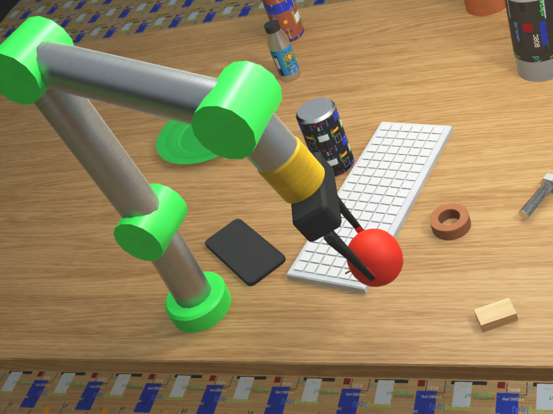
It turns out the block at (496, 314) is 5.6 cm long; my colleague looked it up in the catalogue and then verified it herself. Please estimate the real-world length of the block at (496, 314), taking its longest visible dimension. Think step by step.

Physical size ≈ 5.6 cm, as given
Answer: 5.6 cm
